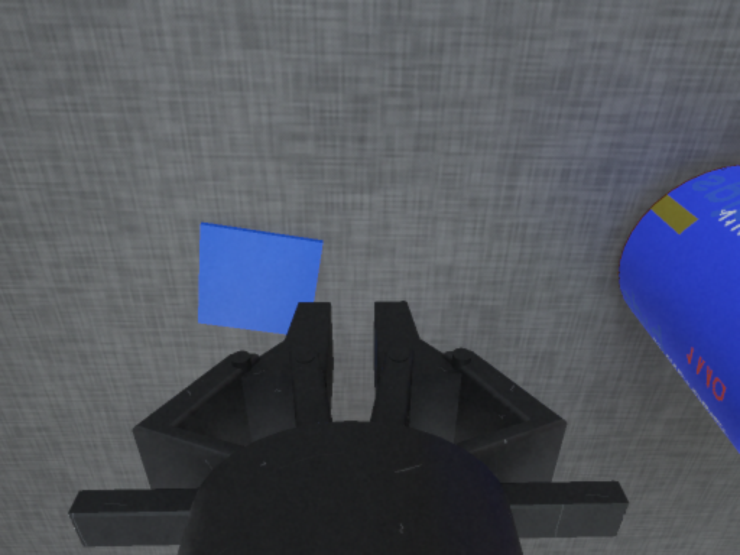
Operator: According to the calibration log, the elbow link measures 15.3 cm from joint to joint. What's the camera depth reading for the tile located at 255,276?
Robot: Around 21.6 cm
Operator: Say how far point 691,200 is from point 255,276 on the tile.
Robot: Around 16.3 cm
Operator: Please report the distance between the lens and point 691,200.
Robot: Around 18.8 cm
